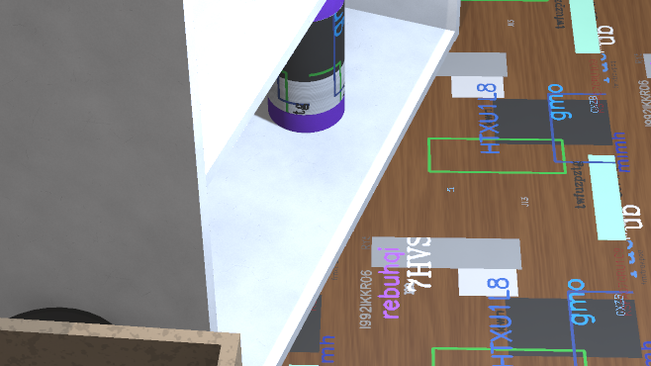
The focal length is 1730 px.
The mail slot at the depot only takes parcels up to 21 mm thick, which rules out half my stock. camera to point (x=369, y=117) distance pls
About 1113 mm

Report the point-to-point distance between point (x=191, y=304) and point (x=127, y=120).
About 110 mm

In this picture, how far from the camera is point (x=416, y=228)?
About 1048 mm

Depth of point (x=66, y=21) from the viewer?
About 733 mm

